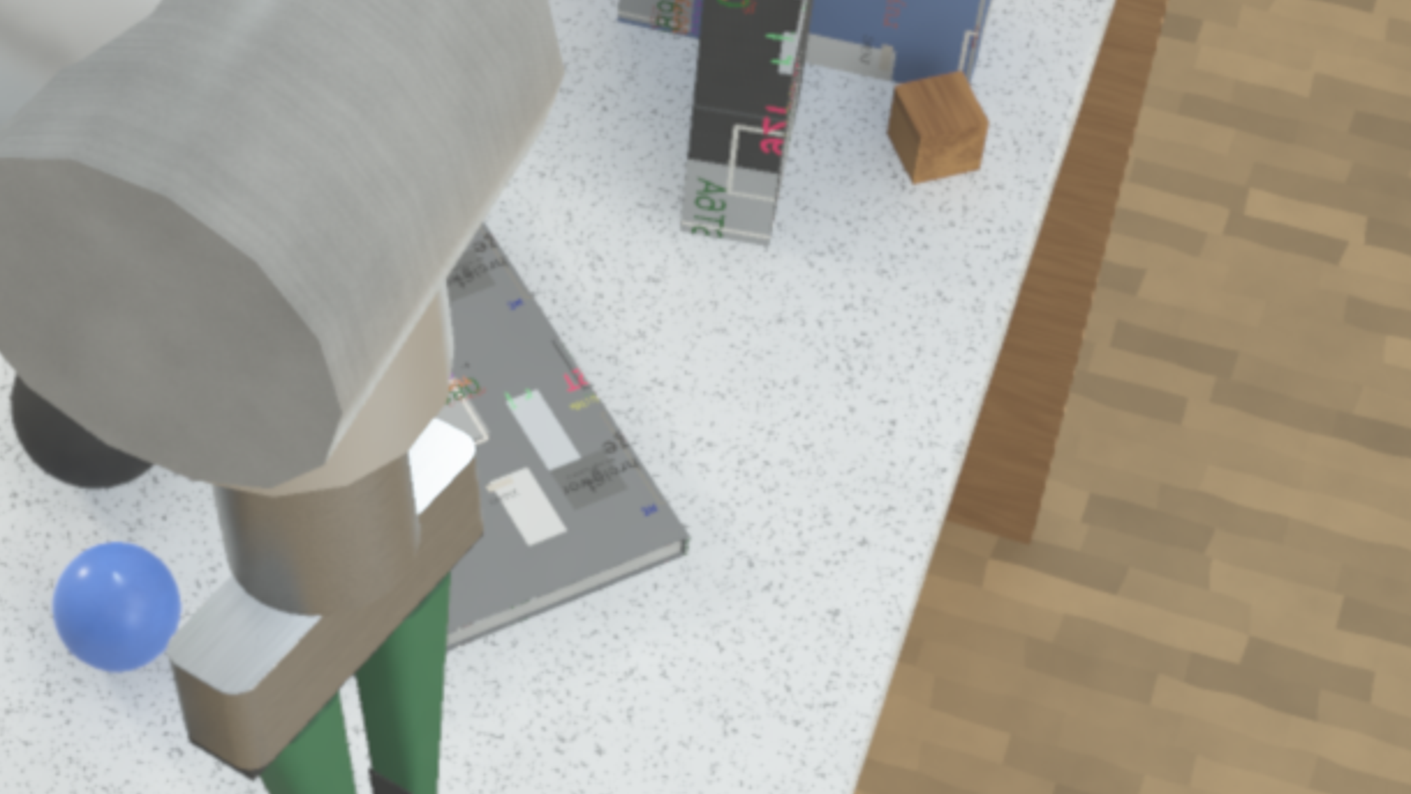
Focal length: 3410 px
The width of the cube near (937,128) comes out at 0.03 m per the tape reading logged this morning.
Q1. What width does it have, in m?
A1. 0.03

